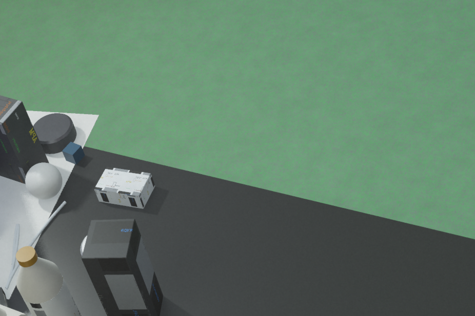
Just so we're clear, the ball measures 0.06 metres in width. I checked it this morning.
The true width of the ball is 0.06 metres.
